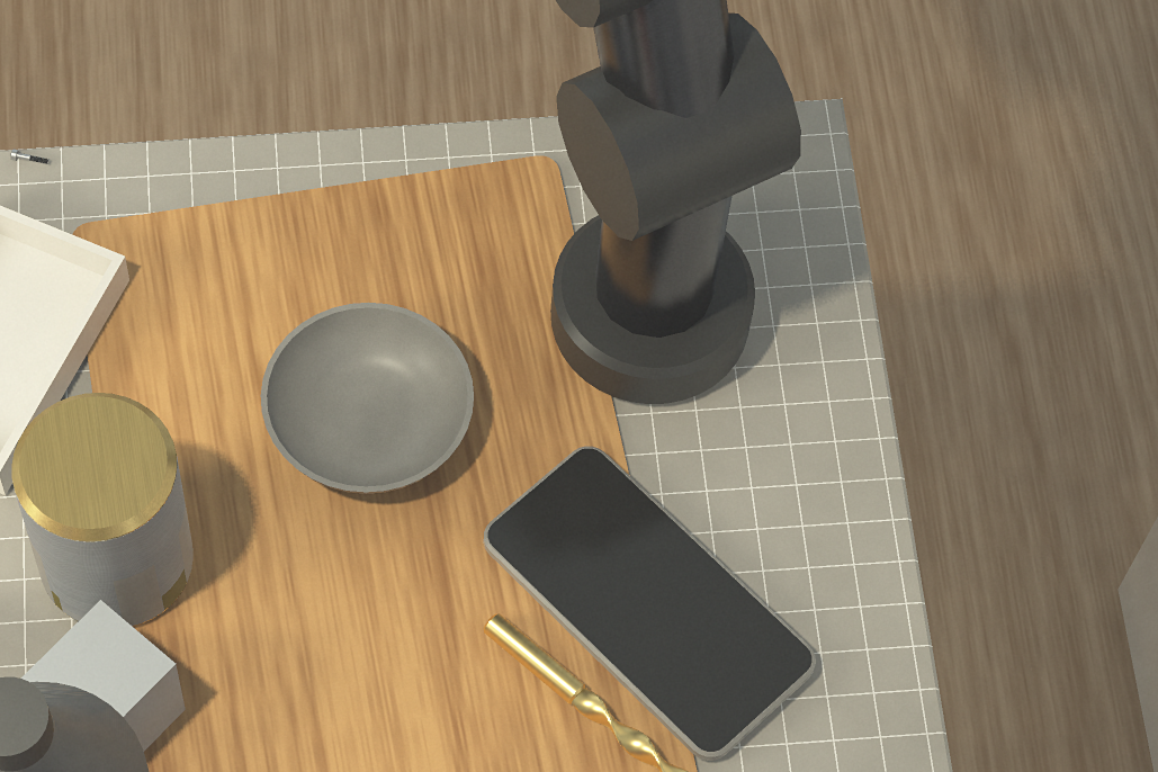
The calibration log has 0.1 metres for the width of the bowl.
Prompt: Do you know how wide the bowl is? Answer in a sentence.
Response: For the bowl, the width is 0.1 metres.

